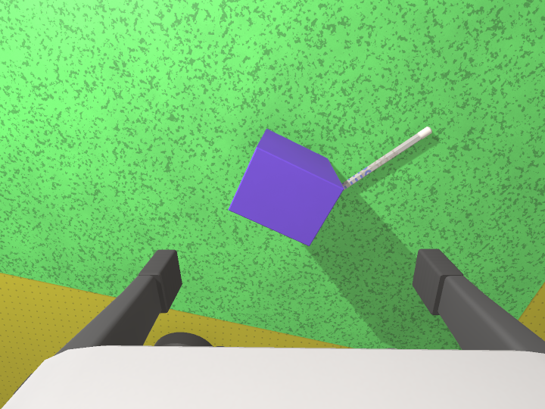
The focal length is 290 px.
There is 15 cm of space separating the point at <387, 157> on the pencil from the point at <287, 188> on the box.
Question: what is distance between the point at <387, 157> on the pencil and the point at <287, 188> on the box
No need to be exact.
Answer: 15 cm

